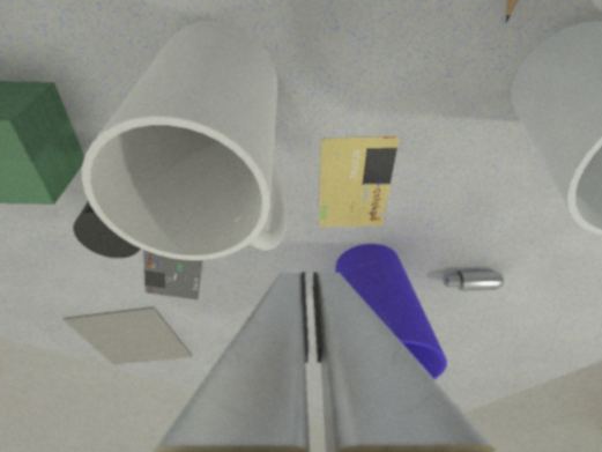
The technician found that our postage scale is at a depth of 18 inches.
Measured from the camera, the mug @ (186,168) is 8 inches away.
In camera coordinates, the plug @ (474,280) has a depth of 14 inches.
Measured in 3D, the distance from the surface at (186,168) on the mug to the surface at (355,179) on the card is 5 inches.
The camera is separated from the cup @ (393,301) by 11 inches.
